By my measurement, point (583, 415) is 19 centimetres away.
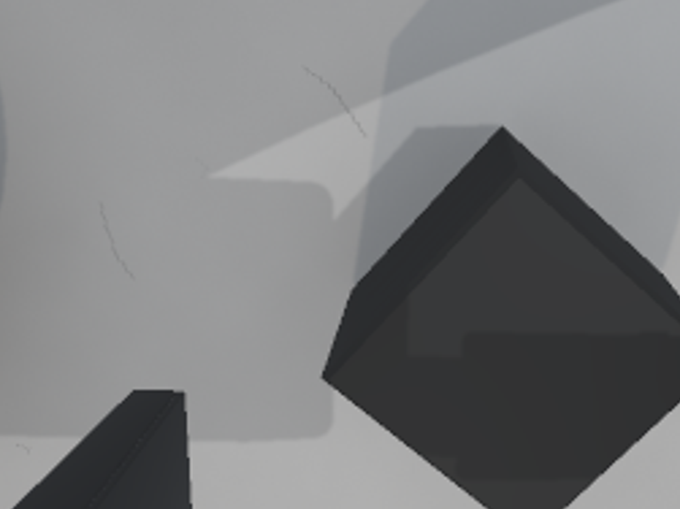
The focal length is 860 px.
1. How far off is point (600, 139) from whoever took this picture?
23.6 centimetres
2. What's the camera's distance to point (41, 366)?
27.8 centimetres
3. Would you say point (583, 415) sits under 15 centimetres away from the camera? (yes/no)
no
